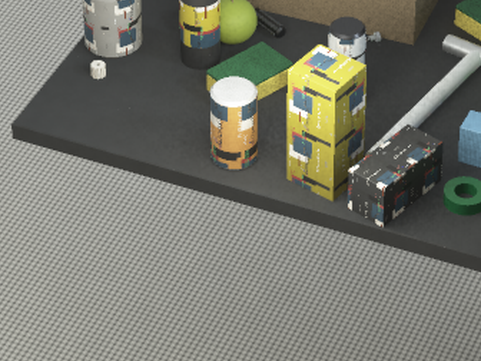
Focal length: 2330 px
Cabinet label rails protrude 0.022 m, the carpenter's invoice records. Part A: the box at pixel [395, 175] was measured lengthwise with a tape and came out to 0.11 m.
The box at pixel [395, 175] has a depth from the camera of 2.28 m.
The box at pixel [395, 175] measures 0.07 m across.
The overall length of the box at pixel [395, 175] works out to 0.11 m.
